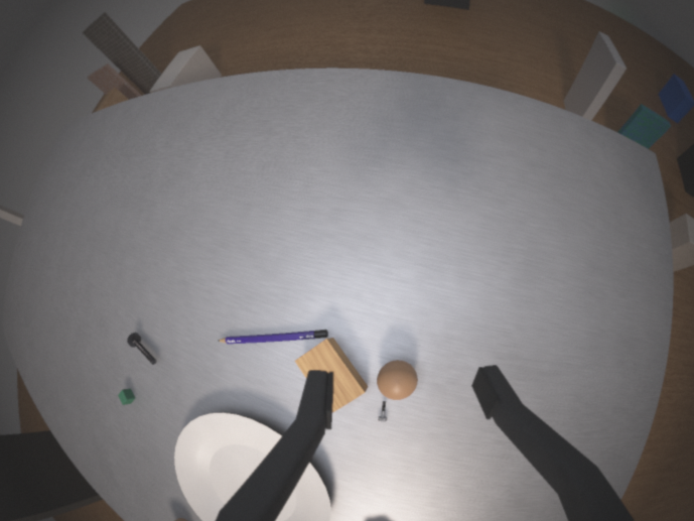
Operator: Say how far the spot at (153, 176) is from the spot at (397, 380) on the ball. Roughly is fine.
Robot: 51 centimeters
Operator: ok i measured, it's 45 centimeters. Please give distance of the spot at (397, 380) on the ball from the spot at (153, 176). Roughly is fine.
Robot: 45 centimeters
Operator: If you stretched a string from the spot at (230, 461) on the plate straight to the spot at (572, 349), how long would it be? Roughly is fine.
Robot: 38 centimeters
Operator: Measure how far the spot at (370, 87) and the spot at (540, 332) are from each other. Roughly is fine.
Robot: 35 centimeters
